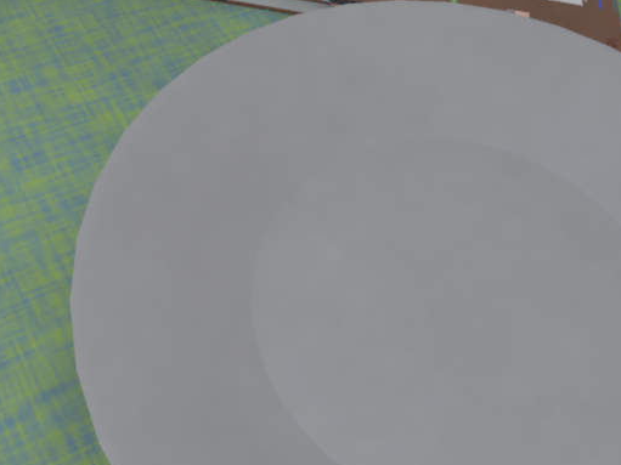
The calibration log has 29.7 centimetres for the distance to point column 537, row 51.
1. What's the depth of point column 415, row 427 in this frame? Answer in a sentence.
It's 22.9 centimetres away.
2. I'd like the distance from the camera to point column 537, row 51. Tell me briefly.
29.7 centimetres from the camera.
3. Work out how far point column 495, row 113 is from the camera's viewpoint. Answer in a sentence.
That's 29.3 centimetres.
